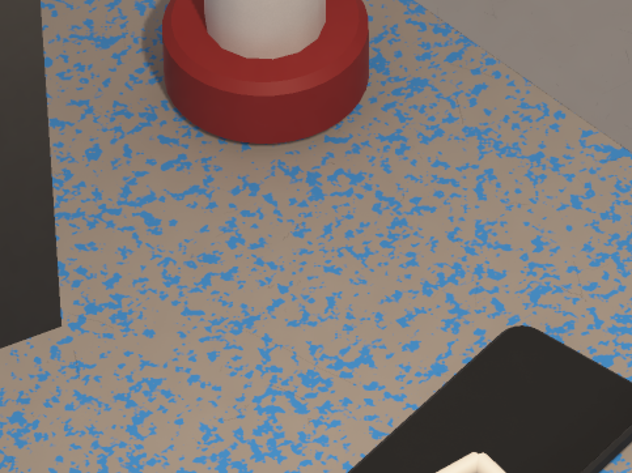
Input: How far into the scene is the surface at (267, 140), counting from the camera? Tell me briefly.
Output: Around 7.7 ft.
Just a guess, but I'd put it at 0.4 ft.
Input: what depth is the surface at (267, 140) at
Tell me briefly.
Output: About 7.7 ft from the camera.
